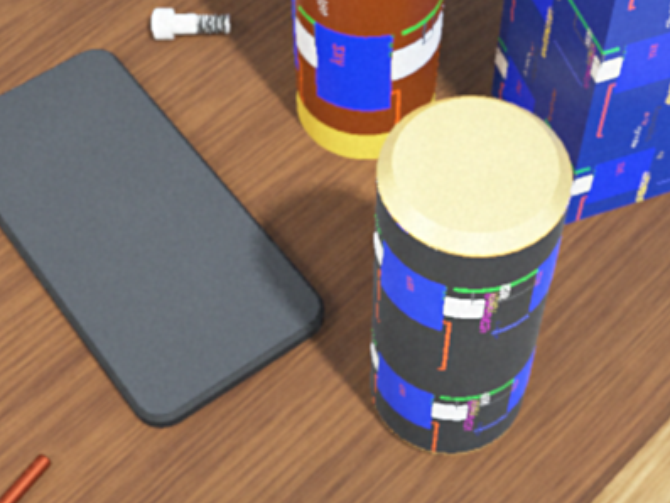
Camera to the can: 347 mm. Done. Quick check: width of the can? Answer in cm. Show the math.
Distance from the camera = 34.7 cm (given)
Opposite edges: (375, 272), (550, 278)
Apparent size = sqrt((550 - 375)^2 + (278 - 272)^2) = 175 px
Focal length: about 1380 px
Real size = distance from the camera * apparent size / focal length = 34.7 * 175 / 1380 = 4.4 cm
